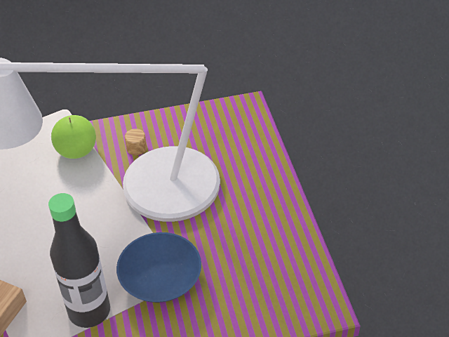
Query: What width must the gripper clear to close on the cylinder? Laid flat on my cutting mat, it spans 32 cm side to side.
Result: 32 cm can't be right. It looks like about 32mm.
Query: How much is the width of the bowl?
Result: Something like 120mm.
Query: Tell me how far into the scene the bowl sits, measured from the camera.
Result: Close to 1125mm.
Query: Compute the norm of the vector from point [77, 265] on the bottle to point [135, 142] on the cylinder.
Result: Straight line: 347mm.
